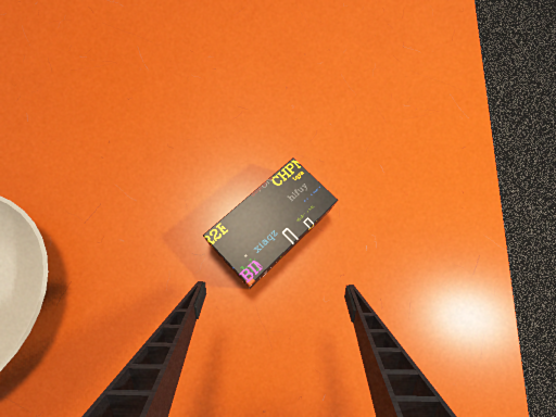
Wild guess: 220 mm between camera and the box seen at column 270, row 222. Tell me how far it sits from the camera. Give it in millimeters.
roughly 238 mm
